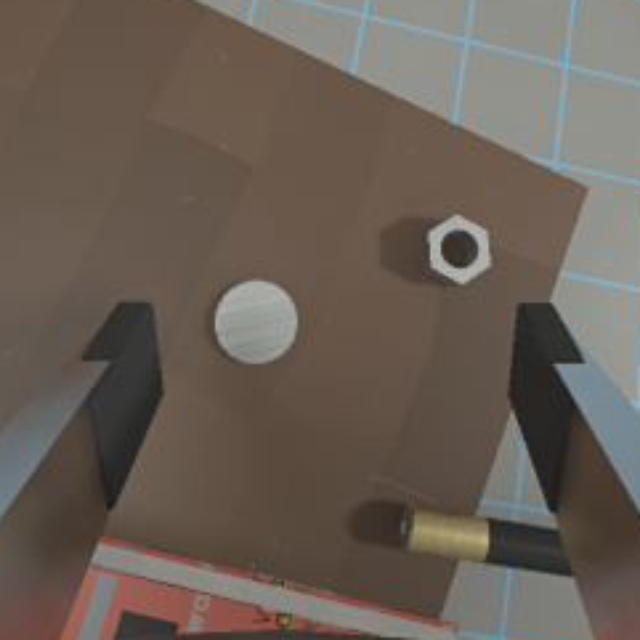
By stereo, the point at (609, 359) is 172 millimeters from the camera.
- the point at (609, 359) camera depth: 172 millimeters
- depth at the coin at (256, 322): 158 millimeters
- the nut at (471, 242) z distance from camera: 162 millimeters
